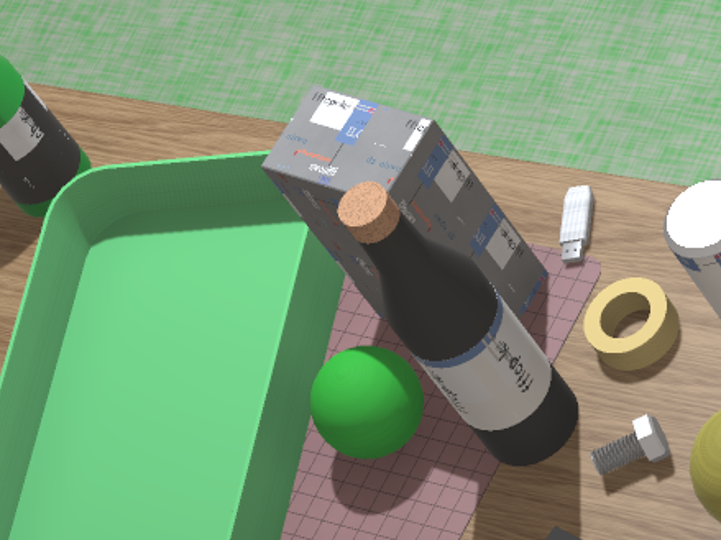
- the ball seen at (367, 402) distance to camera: 10ft
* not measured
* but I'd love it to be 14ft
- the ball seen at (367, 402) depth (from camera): 10ft
